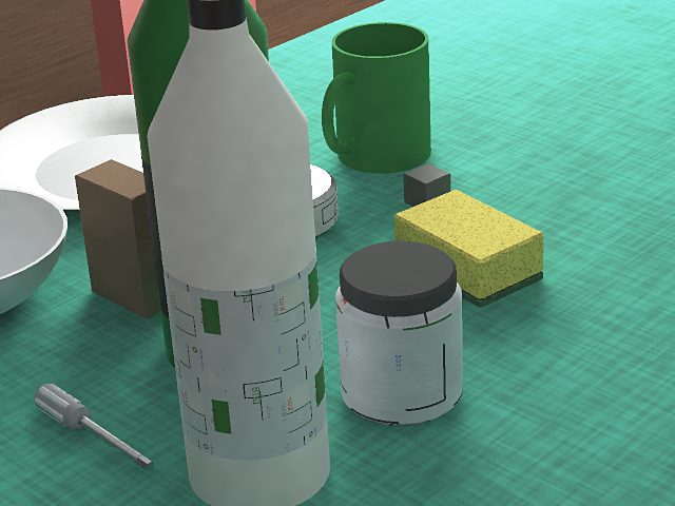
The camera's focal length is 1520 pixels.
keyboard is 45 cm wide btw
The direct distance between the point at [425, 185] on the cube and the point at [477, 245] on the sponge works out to 13 cm.
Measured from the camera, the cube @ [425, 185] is 122 cm away.
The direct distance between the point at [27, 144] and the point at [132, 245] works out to 32 cm.
